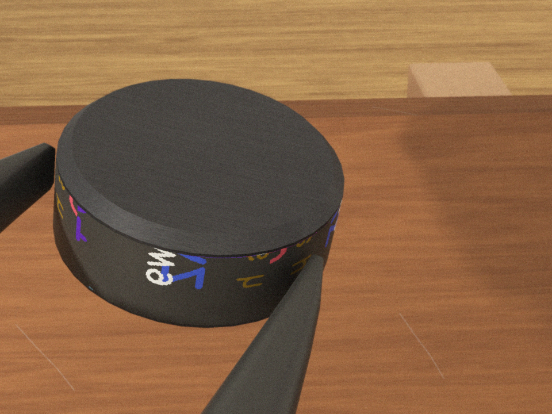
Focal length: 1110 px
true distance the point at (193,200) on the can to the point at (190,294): 2.5 centimetres
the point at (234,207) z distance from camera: 30.5 centimetres
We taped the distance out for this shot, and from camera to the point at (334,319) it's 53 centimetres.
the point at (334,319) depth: 53 centimetres
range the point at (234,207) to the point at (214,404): 6.8 centimetres
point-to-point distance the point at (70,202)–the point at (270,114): 7.3 centimetres
